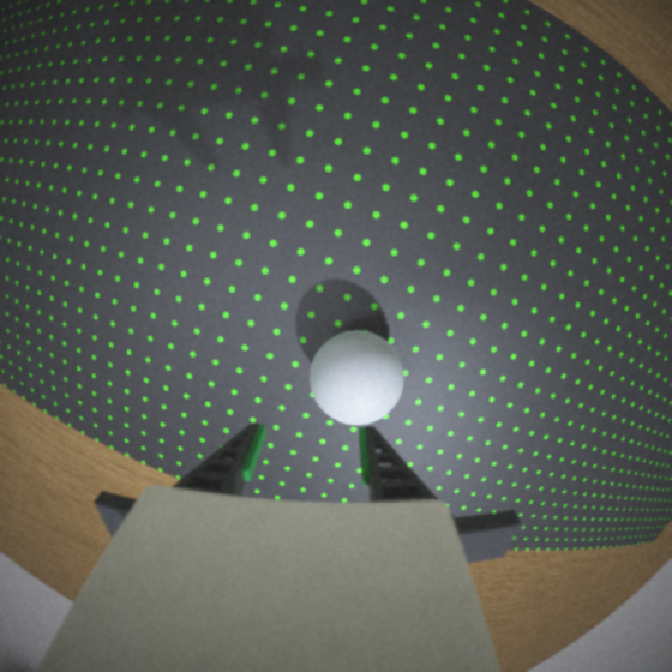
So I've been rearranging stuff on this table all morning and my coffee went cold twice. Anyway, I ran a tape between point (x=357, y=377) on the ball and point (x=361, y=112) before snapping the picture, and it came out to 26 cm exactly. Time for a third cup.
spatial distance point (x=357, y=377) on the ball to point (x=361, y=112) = 26 cm
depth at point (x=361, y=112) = 29.4 cm
